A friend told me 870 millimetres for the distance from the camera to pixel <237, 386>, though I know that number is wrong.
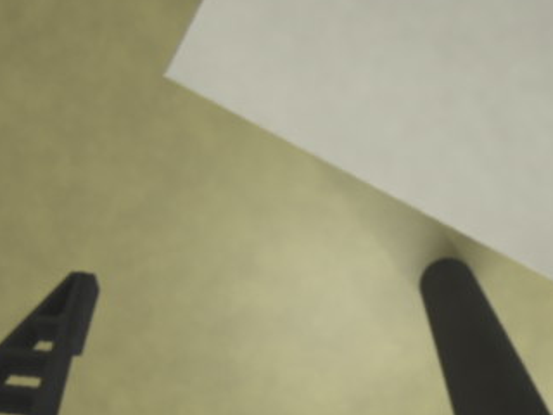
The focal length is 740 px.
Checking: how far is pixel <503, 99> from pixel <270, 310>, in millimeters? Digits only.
919

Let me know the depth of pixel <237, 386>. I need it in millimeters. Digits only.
1217

